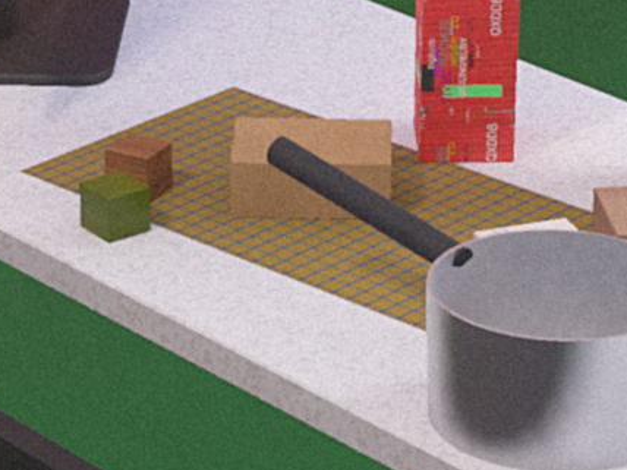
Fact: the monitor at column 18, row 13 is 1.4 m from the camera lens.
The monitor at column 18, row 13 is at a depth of 1.4 m.
